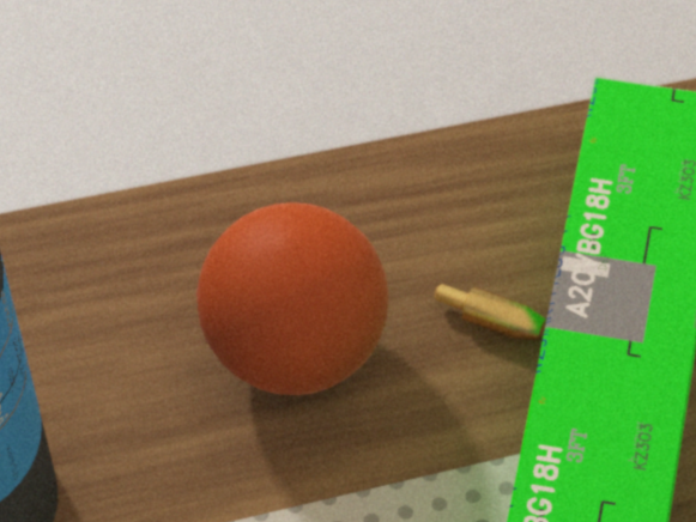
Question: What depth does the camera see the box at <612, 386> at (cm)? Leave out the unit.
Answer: 68.5

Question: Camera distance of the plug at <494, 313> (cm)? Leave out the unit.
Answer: 73.3

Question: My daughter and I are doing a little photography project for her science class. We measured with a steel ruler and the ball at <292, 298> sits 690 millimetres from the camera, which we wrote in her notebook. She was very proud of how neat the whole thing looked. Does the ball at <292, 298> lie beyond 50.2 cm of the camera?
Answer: Yes.

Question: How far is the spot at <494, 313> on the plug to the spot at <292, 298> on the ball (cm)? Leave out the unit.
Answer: 7.8

